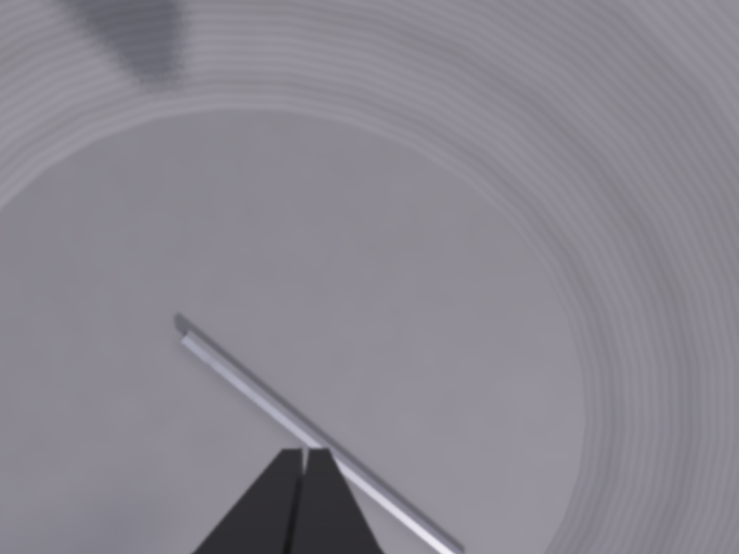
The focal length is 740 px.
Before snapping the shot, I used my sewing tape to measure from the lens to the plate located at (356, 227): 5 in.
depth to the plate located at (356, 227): 5 in
